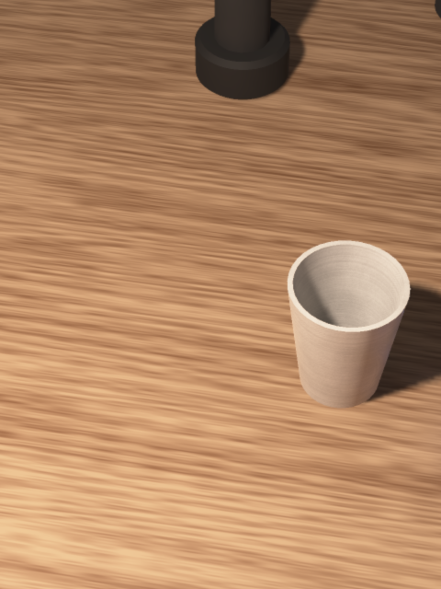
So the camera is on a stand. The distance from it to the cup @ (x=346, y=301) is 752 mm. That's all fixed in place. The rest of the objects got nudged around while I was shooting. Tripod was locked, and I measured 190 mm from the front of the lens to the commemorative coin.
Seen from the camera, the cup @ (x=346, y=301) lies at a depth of 752 mm.
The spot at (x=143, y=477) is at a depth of 718 mm.
